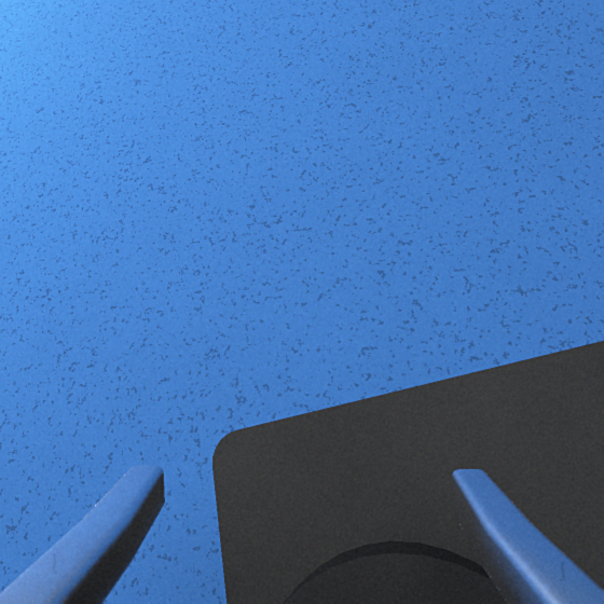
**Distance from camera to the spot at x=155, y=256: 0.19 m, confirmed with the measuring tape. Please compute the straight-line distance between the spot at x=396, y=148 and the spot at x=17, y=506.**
0.214 m.

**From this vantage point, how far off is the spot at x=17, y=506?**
0.159 m.

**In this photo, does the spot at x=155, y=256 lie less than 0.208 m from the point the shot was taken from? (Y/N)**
Y.

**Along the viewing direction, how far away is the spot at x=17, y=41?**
0.282 m.

